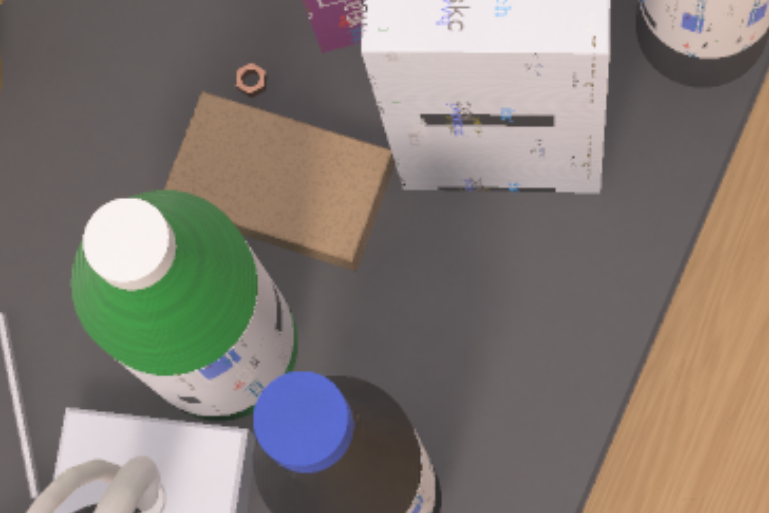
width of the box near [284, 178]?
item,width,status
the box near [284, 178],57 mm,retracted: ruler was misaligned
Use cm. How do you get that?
Depth: about 83.9 cm
Edges: (259, 240), (297, 121)
Size in the image = sqrt((297 - 259)^2 + (240 - 121)^2) = 125 px
Focal length: about 1900 px
True size = depth * size in the image / focal length = 83.9 * 125 / 1900 = 5.5 cm
